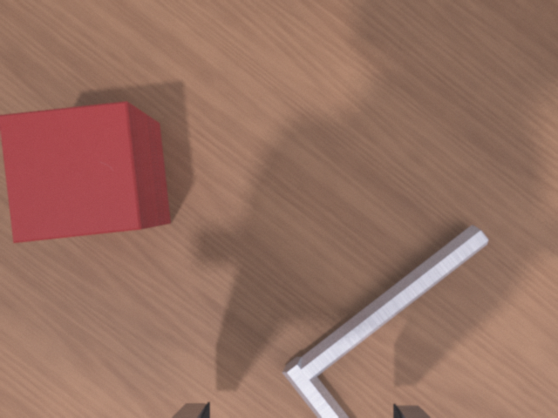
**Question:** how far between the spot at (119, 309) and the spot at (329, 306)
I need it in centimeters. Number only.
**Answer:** 7.9

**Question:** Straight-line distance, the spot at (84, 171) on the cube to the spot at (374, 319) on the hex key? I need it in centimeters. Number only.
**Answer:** 10.8

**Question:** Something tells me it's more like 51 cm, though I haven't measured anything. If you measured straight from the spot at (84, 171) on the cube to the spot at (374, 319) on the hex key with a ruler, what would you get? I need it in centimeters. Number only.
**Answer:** 10.8

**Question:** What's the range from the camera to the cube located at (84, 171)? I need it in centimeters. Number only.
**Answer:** 13

